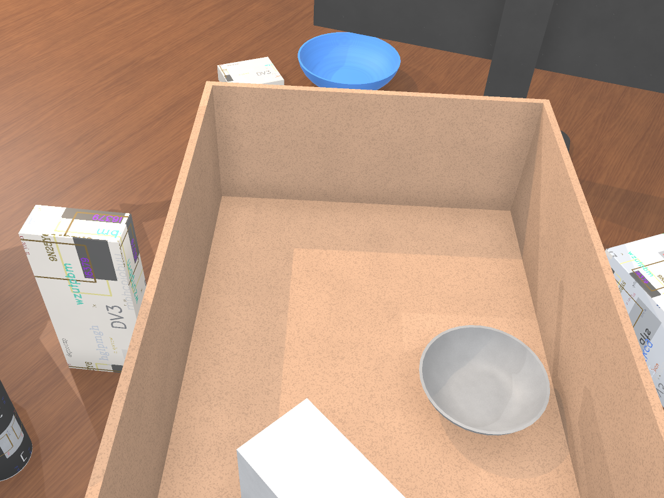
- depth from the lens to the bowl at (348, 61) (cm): 116
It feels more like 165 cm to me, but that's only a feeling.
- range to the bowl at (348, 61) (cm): 116
